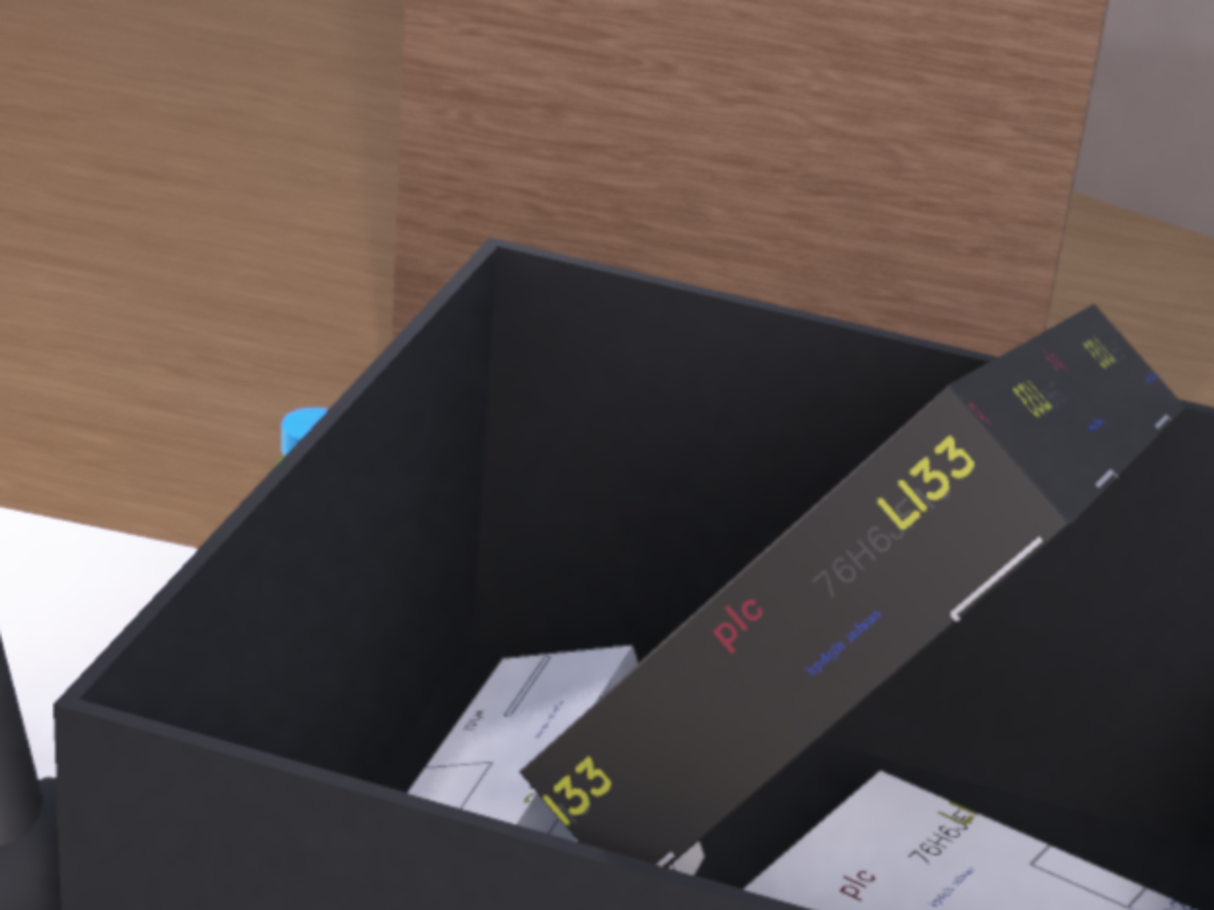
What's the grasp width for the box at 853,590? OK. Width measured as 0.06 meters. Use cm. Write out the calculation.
Actual size ≈ 6.0 cm (from the question)
So the width is 6.0 cm.
